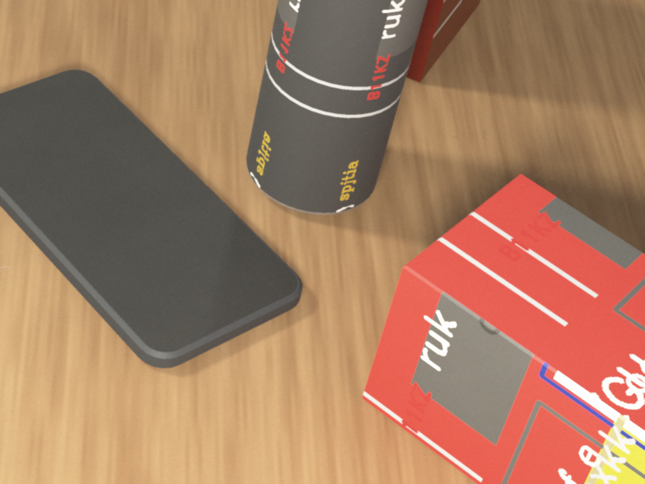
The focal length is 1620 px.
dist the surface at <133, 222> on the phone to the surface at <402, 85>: 11 centimeters.
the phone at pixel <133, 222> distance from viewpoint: 60 centimeters.
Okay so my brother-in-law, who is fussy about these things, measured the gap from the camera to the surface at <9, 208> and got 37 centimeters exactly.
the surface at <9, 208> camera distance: 37 centimeters.
